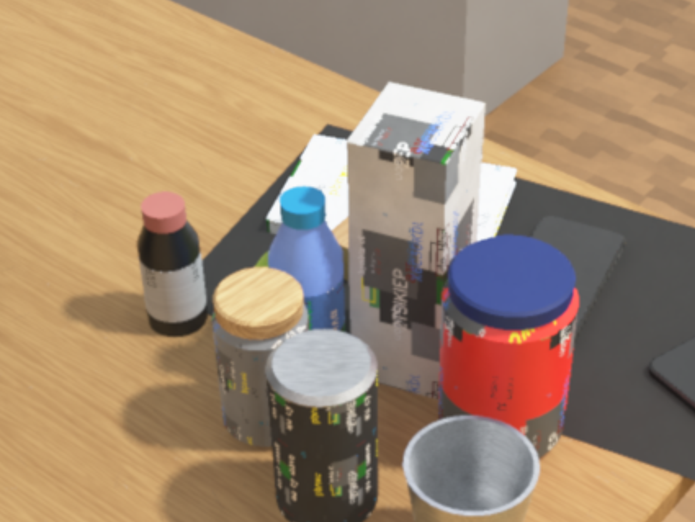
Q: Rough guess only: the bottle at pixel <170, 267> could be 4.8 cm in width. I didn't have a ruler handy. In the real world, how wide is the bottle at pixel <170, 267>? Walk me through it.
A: Depth: about 101.6 cm
Opposite edges: (141, 268), (199, 260)
Size in the image = sqrt((199 - 141)^2 + (268 - 260)^2) = 59 px
Focal length: about 1450 px
Real size = depth * size in the image / focal length = 101.6 * 59 / 1450 = 4.1 cm
